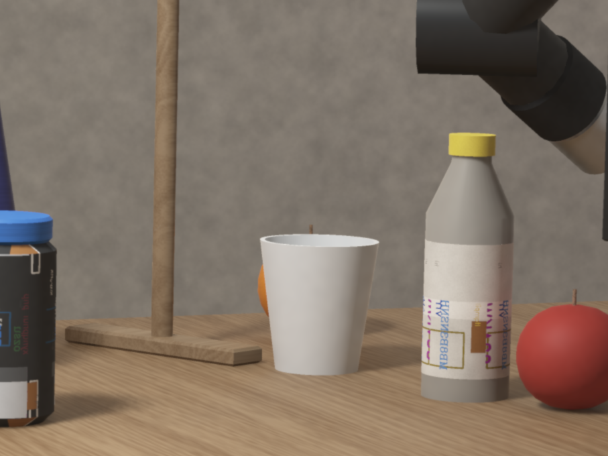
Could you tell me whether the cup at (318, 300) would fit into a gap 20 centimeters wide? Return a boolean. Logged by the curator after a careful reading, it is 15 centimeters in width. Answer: True.
